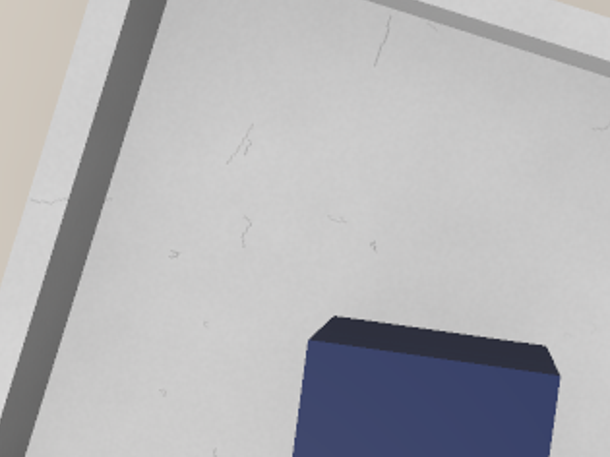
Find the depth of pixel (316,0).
7.8 inches

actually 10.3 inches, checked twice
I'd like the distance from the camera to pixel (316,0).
10.3 inches

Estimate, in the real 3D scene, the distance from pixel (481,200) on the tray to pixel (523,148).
0.5 inches

